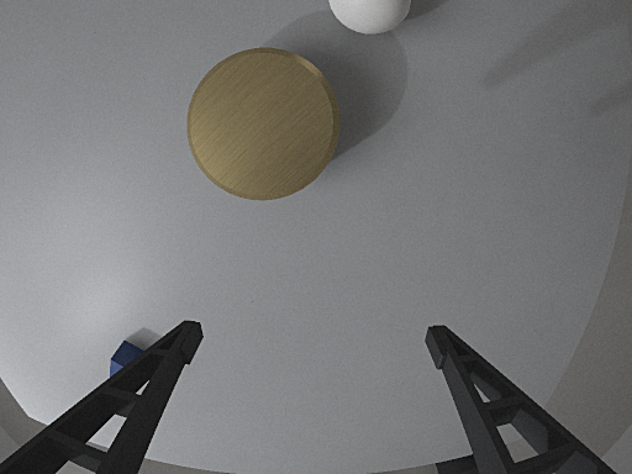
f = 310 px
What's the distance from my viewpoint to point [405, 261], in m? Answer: Close to 0.218 m.
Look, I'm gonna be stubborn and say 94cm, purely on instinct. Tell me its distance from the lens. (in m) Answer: Its depth is about 0.218 m.
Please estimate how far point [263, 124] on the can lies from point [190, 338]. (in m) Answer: Just about 0.109 m.
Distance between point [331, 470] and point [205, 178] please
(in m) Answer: 0.394 m or so.
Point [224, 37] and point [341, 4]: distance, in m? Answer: Roughly 0.08 m.
